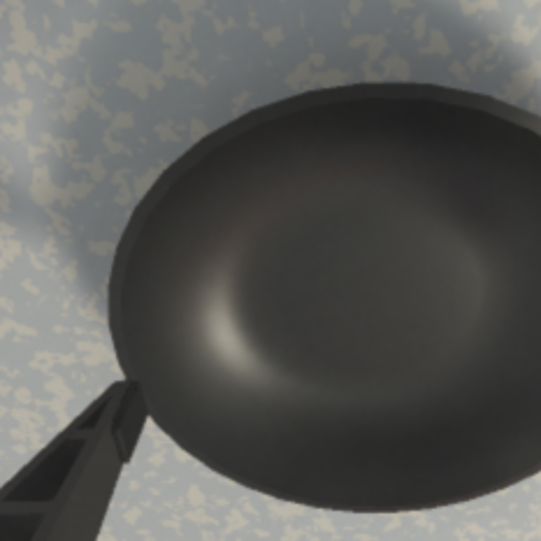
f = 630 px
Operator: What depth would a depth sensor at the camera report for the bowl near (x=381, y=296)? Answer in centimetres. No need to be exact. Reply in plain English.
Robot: Along the camera's viewing axis, the bowl near (x=381, y=296) is 17 centimeters out.
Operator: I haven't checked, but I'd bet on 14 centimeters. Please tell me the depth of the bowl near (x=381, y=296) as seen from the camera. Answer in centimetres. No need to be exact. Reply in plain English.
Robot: The bowl near (x=381, y=296) sits 17 centimeters from the camera.
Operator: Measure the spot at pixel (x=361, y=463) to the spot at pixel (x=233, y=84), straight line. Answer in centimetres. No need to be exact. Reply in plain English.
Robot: Taking depth into account, the spot at pixel (x=361, y=463) and the spot at pixel (x=233, y=84) are 12 centimeters apart.
